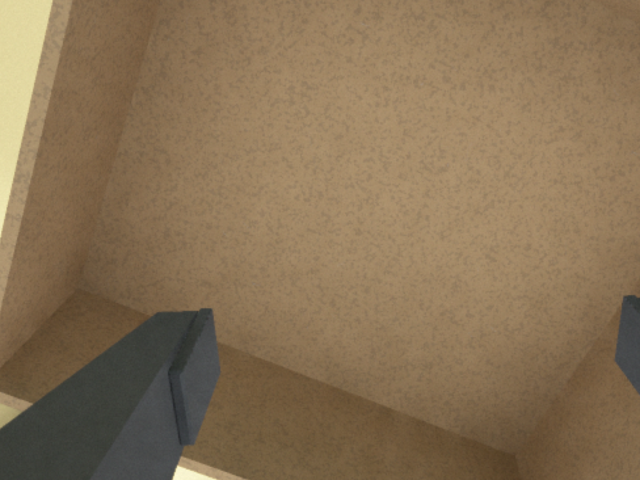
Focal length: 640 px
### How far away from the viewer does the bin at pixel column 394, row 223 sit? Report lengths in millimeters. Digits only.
186

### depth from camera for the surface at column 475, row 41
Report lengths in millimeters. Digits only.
165

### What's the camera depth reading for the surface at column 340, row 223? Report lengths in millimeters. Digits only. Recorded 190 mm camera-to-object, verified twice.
190

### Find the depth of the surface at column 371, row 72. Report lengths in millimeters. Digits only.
173

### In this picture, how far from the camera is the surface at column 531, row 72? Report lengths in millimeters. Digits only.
169

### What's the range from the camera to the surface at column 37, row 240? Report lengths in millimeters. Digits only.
154

